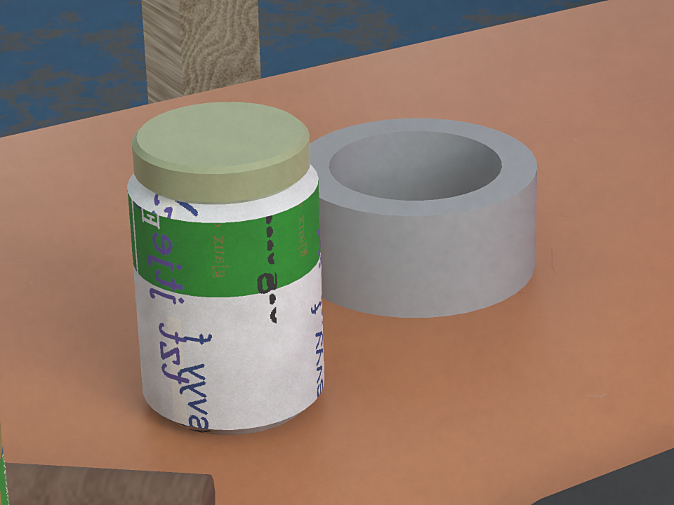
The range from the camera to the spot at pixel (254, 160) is 719mm.
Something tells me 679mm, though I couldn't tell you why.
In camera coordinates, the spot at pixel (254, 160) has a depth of 719mm.
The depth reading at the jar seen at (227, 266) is 728mm.
